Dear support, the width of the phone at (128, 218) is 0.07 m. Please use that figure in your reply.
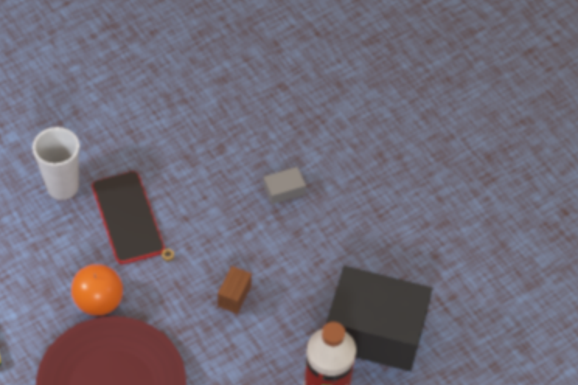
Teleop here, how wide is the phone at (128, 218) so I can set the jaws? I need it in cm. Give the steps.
Actual size ≈ 7.0 cm (your figure)
There's nothing to calculate: the width is 7.0 cm.
